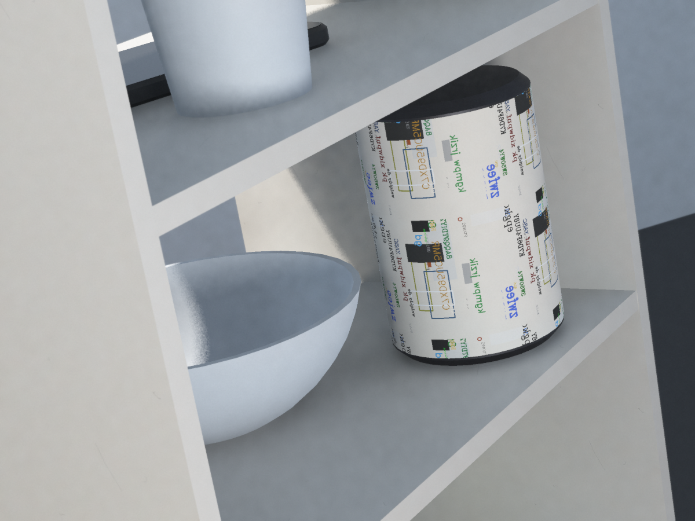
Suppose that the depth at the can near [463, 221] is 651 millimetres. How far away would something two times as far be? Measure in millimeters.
1302 millimetres
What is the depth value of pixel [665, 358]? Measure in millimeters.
3611 millimetres
